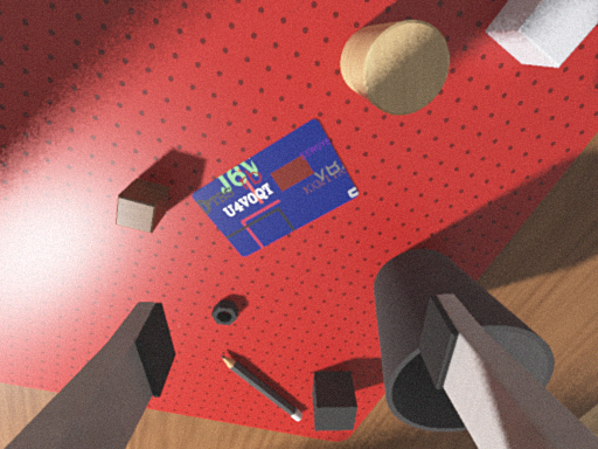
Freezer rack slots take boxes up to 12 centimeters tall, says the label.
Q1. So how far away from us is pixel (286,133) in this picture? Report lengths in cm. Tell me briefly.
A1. Looks like 18 centimeters.

